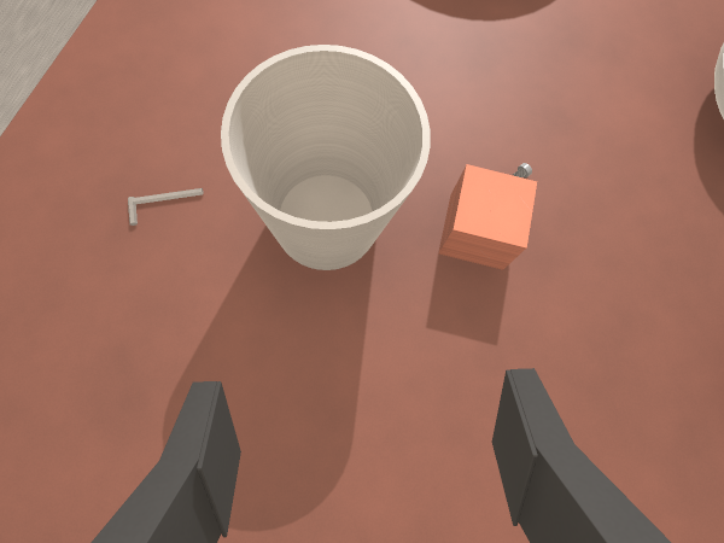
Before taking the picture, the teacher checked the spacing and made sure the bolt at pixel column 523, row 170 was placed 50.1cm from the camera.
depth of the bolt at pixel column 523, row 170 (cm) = 50.1
